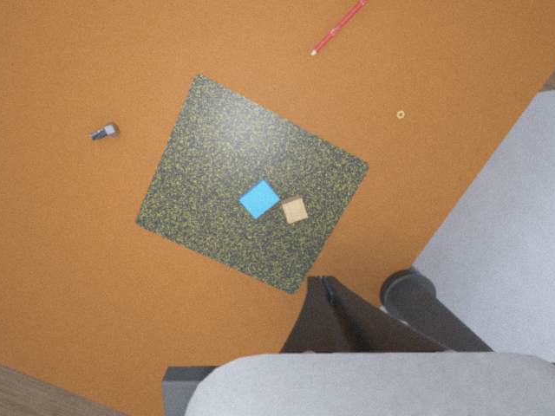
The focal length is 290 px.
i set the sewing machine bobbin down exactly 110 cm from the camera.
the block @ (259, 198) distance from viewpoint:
42.9 cm
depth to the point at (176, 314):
49.9 cm
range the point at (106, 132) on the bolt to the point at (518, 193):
81.9 cm
